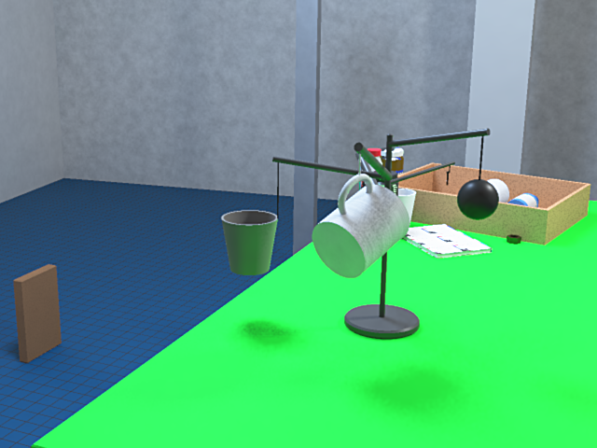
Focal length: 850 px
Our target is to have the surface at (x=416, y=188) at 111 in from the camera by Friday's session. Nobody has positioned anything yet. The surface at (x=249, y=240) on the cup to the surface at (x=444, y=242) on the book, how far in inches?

23.5

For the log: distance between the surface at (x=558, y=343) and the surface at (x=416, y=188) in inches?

35.1

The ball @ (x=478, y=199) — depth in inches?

45.5

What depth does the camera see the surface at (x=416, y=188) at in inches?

83.9

